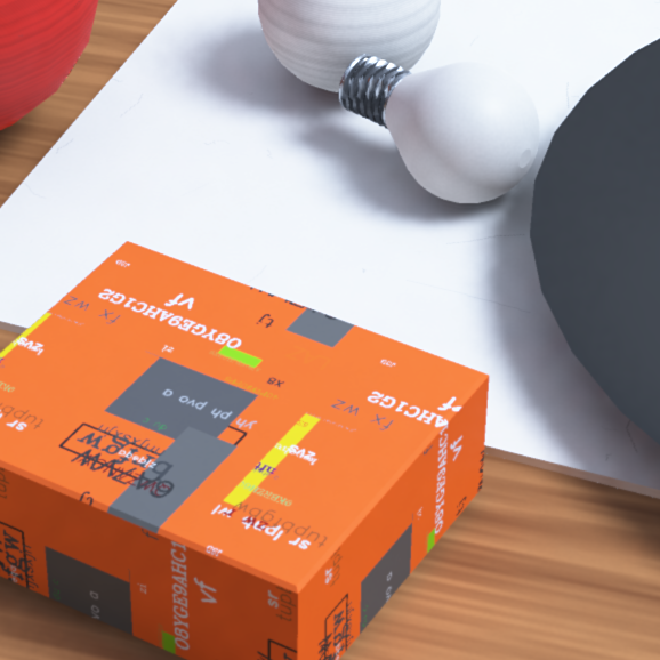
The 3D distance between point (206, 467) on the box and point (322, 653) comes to 39 millimetres.
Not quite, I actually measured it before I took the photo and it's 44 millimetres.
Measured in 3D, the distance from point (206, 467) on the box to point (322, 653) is 44 millimetres.
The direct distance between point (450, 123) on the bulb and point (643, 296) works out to 67 millimetres.
